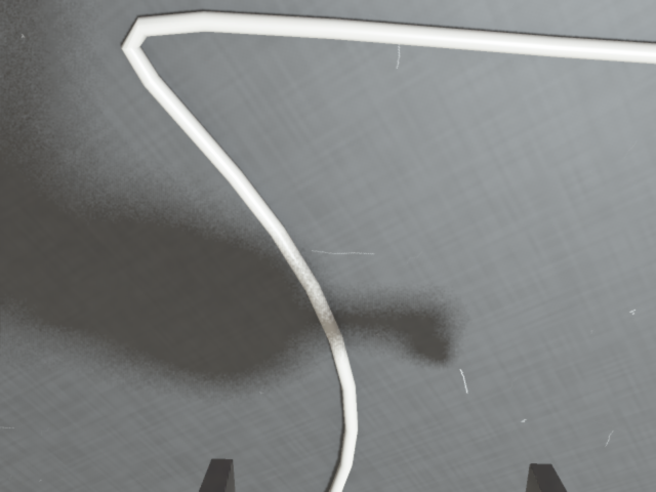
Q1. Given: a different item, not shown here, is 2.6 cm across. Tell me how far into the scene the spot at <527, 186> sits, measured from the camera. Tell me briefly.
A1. Approximately 15.8 cm.

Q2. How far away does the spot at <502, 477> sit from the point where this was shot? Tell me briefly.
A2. 21.9 cm from the camera.

